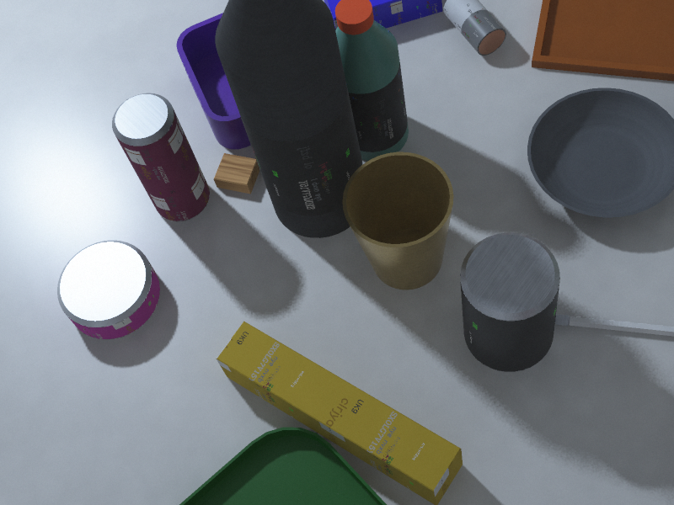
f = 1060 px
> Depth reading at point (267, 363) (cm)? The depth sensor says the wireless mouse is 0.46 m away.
85.9 centimeters
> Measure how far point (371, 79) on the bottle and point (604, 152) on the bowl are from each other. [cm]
23 centimeters
